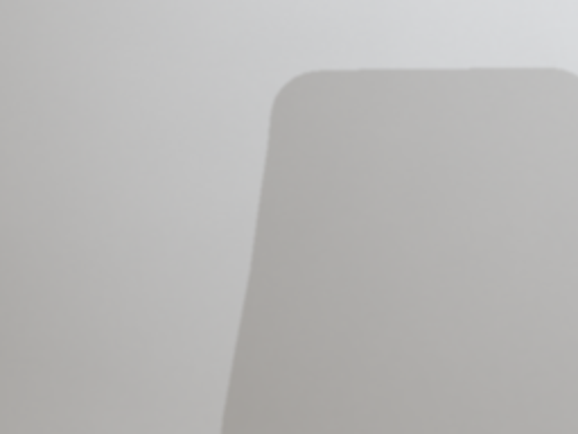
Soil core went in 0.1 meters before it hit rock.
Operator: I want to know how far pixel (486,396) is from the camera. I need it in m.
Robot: 0.05 m
